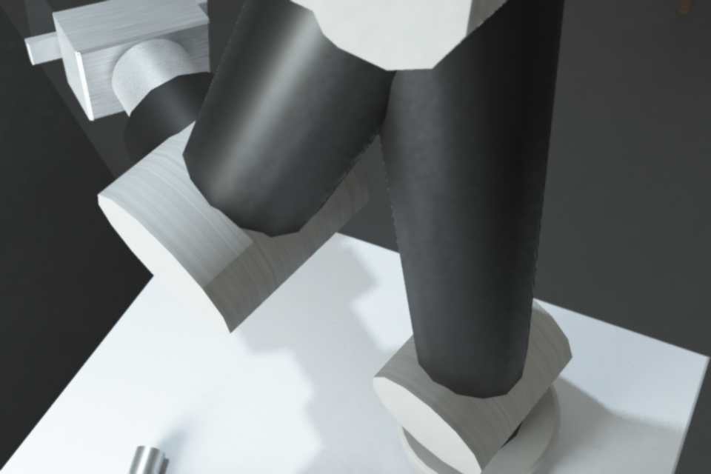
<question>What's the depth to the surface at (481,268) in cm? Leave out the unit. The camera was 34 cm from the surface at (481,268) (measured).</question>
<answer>34</answer>
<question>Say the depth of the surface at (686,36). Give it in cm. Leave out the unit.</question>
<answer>193.6</answer>
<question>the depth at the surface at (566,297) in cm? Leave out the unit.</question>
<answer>153.1</answer>
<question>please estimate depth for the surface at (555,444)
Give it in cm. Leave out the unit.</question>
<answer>54.4</answer>
